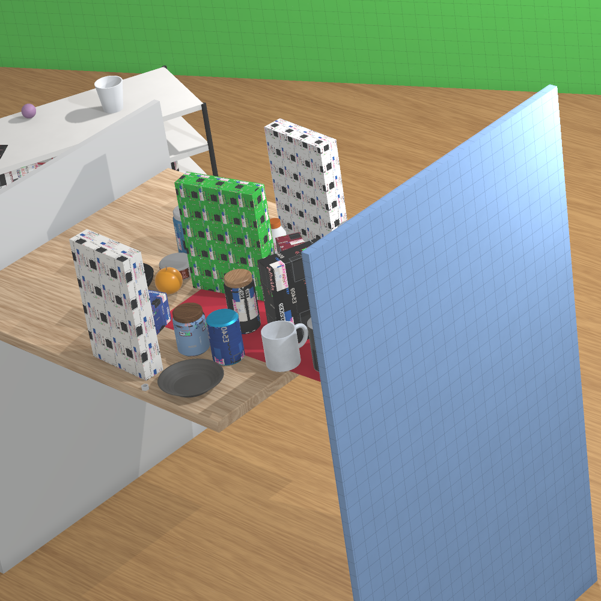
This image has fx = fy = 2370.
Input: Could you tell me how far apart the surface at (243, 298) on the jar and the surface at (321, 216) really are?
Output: roughly 0.39 m
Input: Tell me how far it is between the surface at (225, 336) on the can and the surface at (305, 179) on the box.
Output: roughly 0.54 m
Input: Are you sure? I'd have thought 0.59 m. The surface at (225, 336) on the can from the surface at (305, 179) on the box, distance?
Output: roughly 0.54 m
